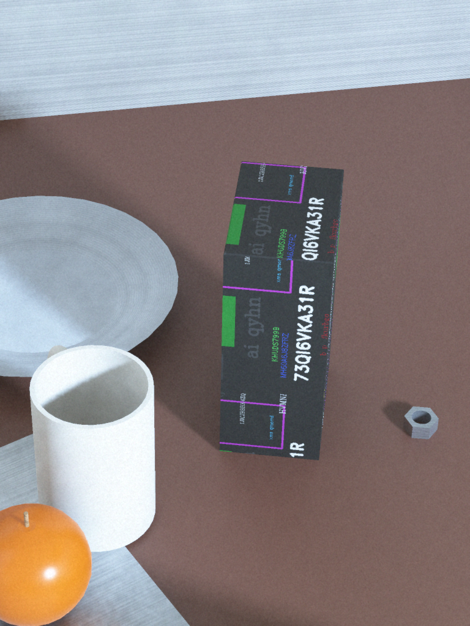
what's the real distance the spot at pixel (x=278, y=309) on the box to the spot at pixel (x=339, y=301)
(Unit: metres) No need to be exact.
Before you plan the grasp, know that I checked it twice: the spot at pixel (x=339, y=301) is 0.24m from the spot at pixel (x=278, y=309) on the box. 0.24m
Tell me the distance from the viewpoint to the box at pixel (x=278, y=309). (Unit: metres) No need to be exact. 1.16m
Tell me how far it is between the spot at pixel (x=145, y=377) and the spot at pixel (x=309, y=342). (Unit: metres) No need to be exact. 0.12m
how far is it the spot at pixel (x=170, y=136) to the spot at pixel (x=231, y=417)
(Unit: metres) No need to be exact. 0.42m
